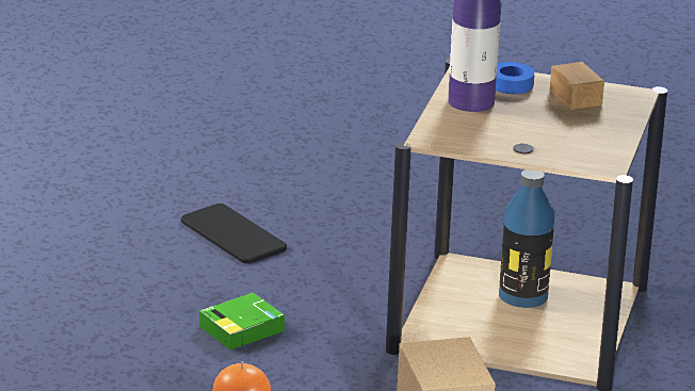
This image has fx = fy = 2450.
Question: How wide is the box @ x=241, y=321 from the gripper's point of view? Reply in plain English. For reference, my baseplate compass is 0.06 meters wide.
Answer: The physical width of the box @ x=241, y=321 comes out to 0.1 meters.

